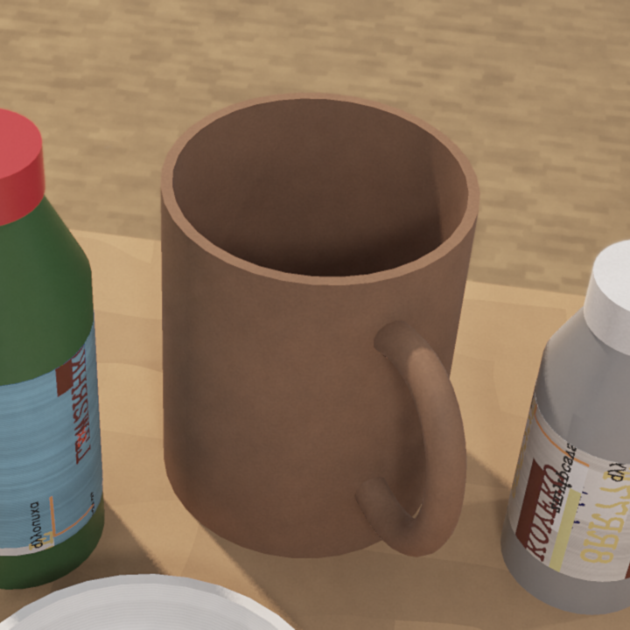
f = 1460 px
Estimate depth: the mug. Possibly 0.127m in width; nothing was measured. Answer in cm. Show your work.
Actual size ~ 7.9 cm
Opposite edges: (162, 325), (458, 325)
Size in pixels = 458 - 162 = 296 px
Depth = focal length * actual size / size in pixels = 1460 * 7.9 / 296 = 39.0 cm
